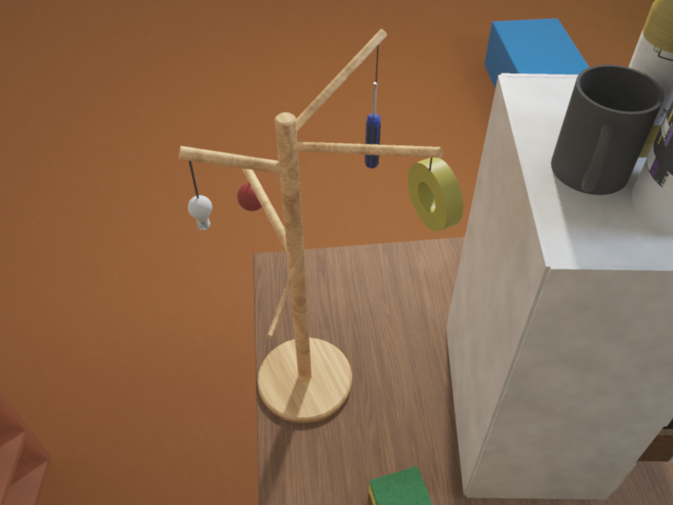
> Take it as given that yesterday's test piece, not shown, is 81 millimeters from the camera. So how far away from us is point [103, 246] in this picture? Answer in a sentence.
Along the camera's viewing axis, point [103, 246] is 2272 millimeters out.
